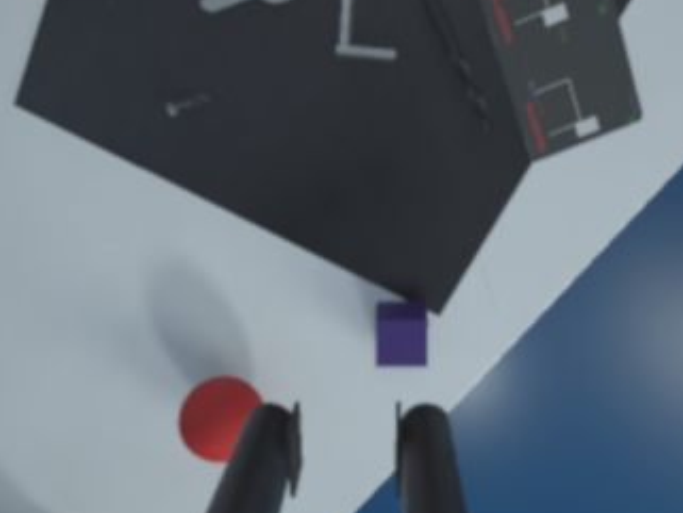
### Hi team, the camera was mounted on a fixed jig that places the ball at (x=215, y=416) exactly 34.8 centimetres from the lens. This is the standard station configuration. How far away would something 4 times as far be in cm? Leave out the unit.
139.2

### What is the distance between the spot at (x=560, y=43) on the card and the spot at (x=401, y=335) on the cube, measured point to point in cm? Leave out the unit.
18.8

